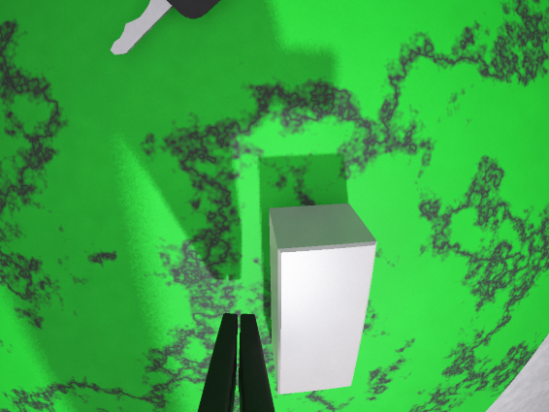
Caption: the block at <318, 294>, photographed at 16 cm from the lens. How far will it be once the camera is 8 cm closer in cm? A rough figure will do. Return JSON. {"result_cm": 8}
